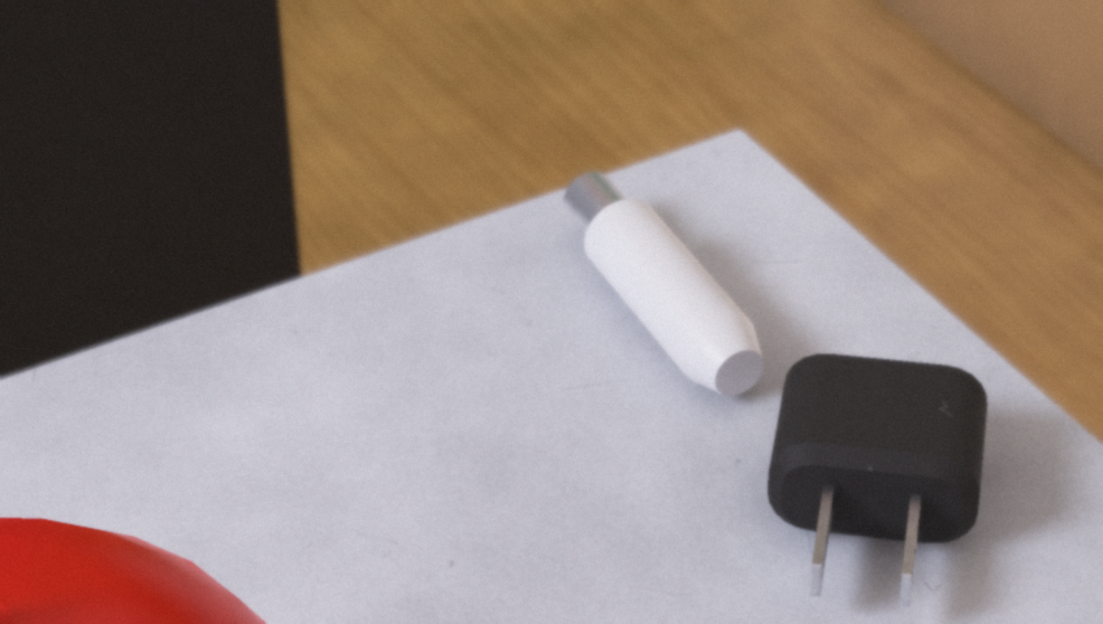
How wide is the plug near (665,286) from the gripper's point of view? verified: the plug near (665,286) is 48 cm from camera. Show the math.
Distance ≈ 48.0 cm (given)
Edges: (632, 310), (694, 256)
Apparent span = sqrt((694 - 632)^2 + (310 - 256)^2) = 82 px
Focal length ≈ 2750 px
Physical span = distance * apparent span / focal length = 48.0 * 82 / 2750 = 1.4 cm
